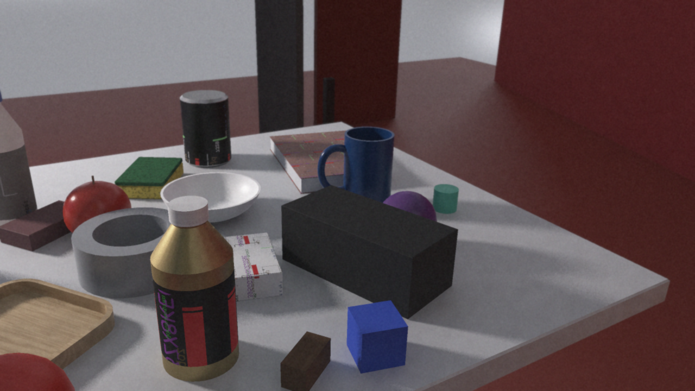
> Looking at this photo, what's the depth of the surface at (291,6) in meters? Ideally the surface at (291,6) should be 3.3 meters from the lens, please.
2.919
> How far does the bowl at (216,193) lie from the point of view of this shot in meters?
0.814
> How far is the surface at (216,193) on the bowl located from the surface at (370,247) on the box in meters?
0.322
